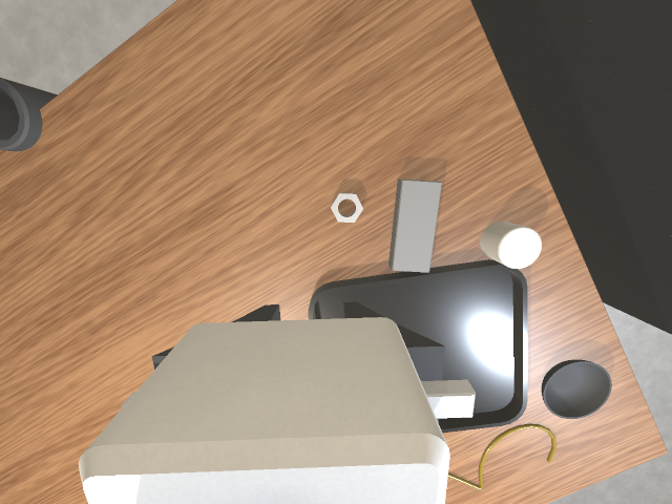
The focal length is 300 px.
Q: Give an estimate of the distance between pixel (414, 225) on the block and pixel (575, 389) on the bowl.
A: 15.6 in
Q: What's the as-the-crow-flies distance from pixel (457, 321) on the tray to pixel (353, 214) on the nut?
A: 9.2 in
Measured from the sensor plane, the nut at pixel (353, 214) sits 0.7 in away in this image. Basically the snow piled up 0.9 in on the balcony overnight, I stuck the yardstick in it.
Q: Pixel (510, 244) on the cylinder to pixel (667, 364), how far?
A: 62.4 in
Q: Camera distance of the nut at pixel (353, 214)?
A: That 0.7 in doesn't fit this picture. I'd estimate 15.8 in.
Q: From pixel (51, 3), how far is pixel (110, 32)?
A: 7.8 in
